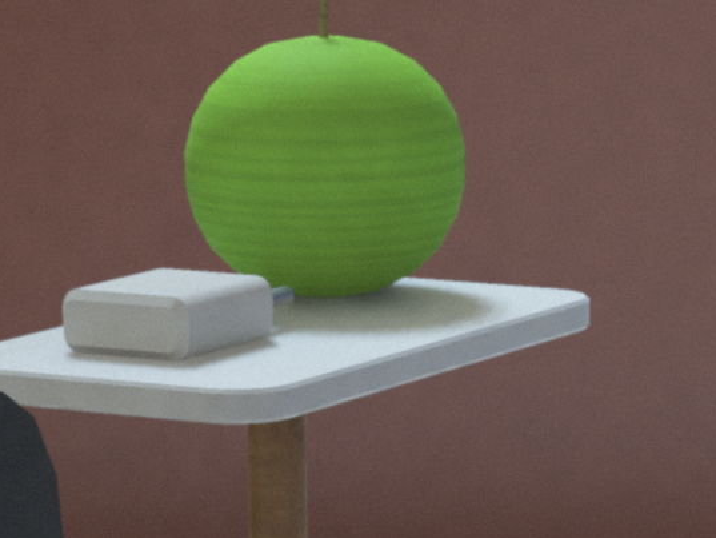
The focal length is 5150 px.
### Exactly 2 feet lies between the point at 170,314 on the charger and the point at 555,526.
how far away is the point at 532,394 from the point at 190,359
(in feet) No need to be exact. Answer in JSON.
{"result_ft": 2}

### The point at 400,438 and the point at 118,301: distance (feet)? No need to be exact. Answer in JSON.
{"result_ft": 2}

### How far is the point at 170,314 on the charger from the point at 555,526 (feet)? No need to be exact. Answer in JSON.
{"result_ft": 2}

